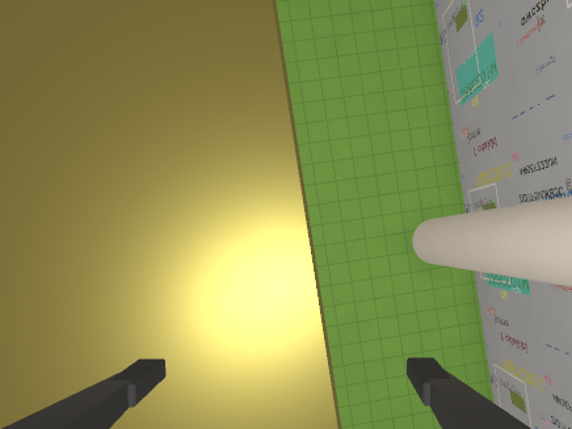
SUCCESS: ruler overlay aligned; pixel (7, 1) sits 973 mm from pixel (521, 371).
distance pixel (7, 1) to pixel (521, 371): 973 mm
